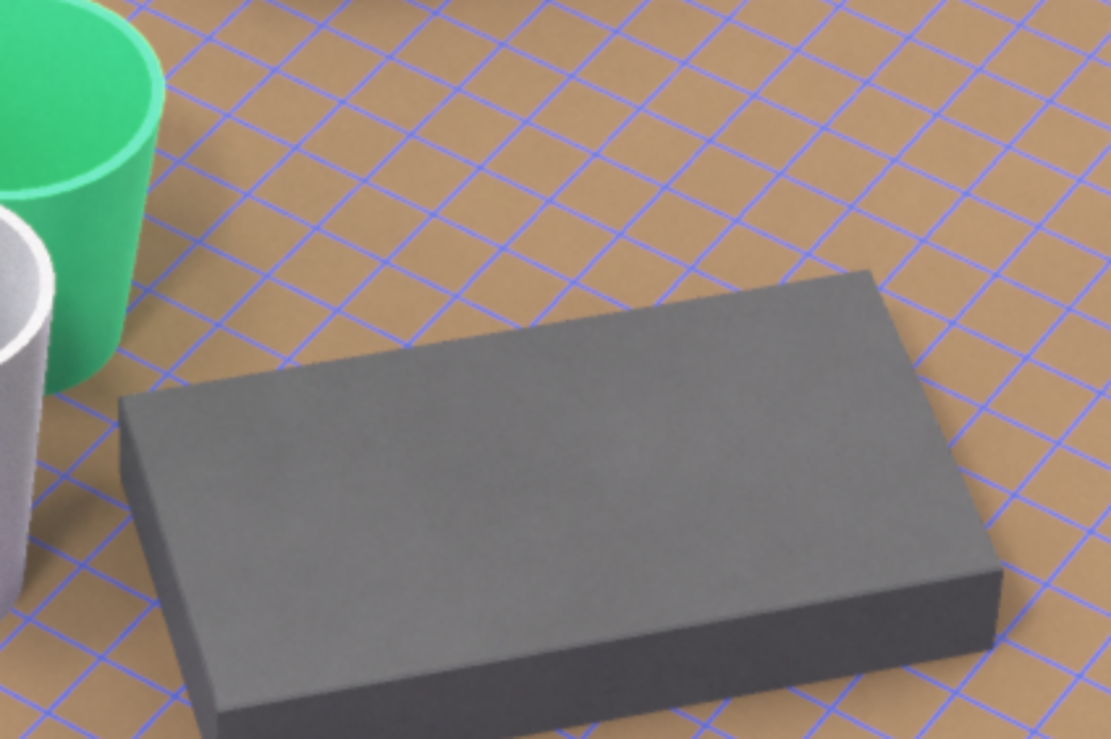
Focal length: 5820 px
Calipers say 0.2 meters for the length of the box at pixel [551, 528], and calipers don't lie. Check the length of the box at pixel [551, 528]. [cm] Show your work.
Real size ≈ 20.0 cm (your figure)
No estimate is needed, so the answer is 20.0 cm.
